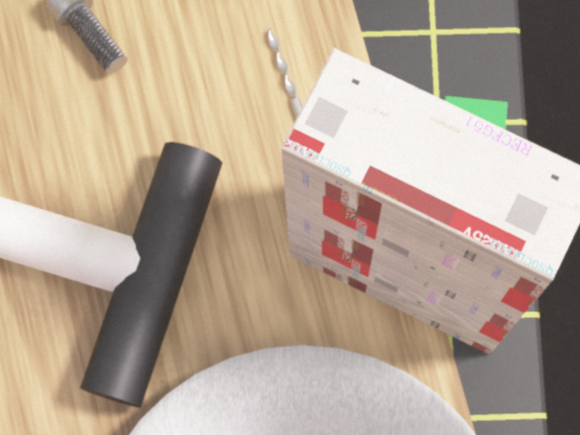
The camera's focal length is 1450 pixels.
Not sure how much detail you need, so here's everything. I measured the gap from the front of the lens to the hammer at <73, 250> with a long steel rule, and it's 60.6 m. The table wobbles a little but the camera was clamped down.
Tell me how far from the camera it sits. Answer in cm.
About 60.6 centimeters, going by the photo. Is 60.6 m a typo?

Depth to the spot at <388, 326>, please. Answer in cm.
62.2 centimeters

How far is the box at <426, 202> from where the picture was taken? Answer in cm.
45.8 centimeters

